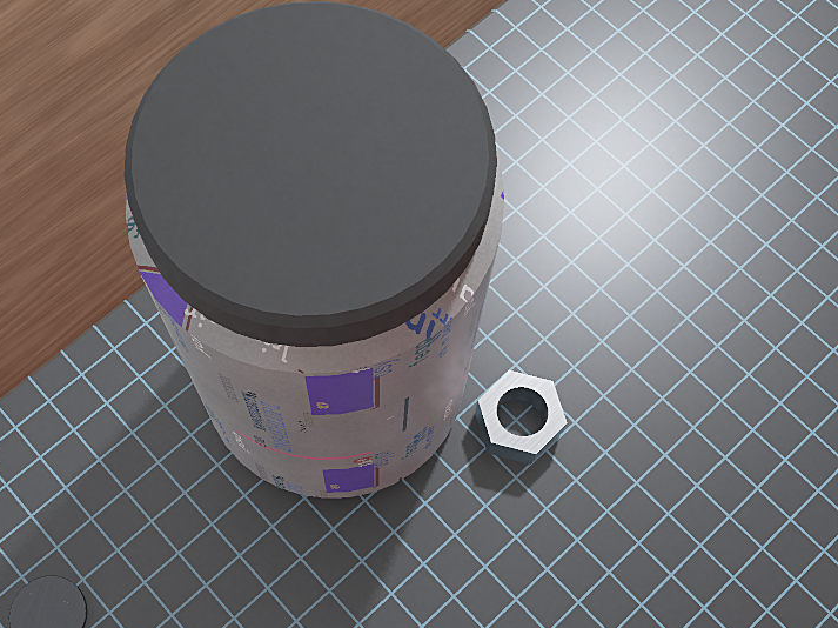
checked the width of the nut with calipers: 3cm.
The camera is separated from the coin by 36cm.
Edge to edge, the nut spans 3cm.
